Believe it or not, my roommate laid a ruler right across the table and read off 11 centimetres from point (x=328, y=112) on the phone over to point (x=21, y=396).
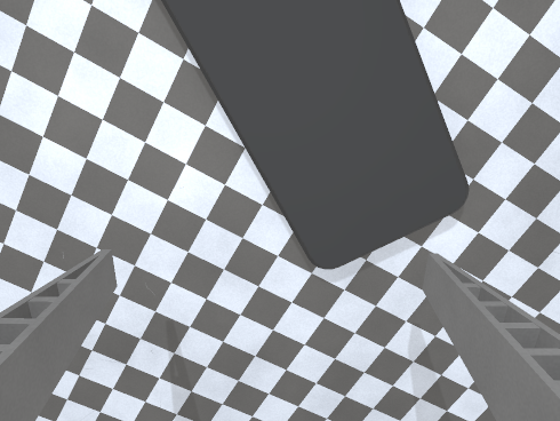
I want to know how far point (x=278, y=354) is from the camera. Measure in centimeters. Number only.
17.4
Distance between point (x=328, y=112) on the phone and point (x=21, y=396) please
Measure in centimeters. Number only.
11
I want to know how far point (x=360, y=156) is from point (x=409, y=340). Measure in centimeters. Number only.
8.9
